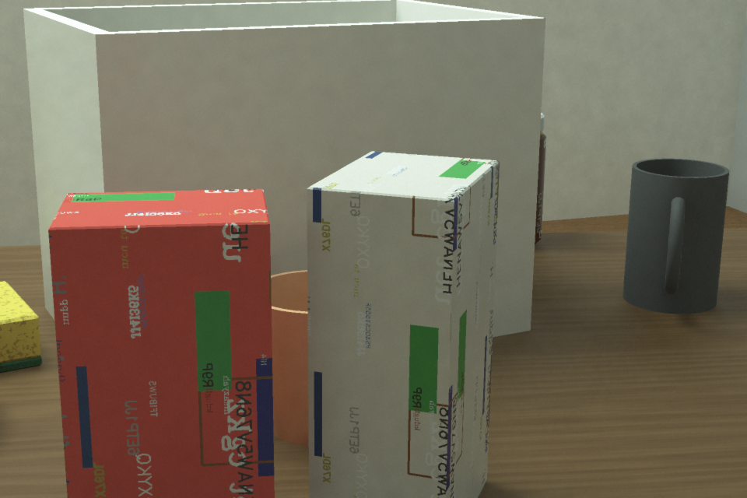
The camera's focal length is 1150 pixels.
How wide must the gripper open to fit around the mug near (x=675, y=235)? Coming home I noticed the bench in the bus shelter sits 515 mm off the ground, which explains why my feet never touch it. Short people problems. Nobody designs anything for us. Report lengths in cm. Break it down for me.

Depth ≈ 86.4 cm
Edges: (627, 232), (722, 239)
Span in the image = √((722 − 627)² + (239 − 232)²) = 95 px
Actual span = depth × span in the image / focal length = 86.4 × 95 / 1150 = 7.1 cm
